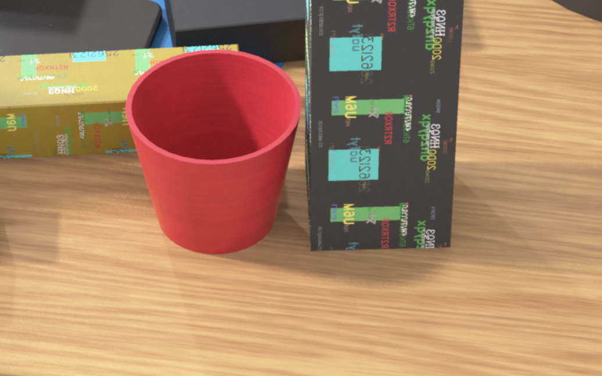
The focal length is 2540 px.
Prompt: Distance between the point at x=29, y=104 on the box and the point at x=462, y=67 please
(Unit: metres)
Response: 0.25

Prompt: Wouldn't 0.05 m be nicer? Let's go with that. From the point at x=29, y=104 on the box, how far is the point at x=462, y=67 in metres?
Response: 0.25

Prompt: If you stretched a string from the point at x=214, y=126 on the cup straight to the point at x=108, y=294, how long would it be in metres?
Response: 0.11

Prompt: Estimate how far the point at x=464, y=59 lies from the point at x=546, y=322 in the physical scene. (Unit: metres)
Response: 0.21

